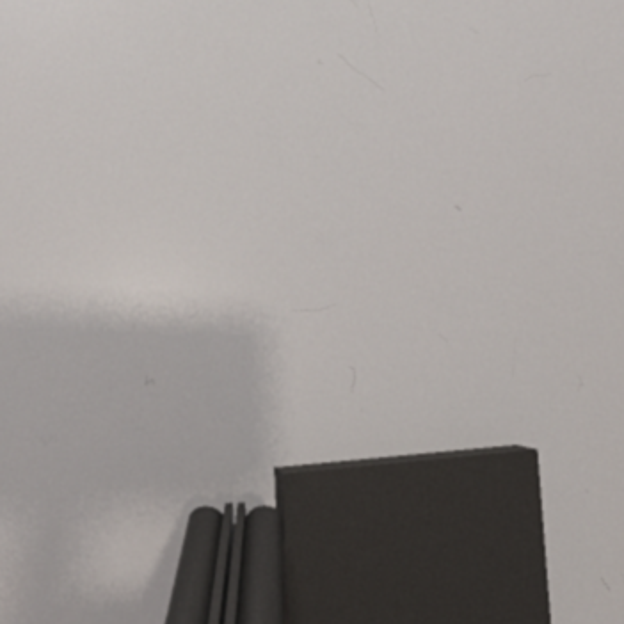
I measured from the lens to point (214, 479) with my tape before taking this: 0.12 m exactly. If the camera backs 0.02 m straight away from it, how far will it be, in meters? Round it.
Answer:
0.14
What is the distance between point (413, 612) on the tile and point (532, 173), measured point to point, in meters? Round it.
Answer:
0.12
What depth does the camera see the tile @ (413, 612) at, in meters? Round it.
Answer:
0.12
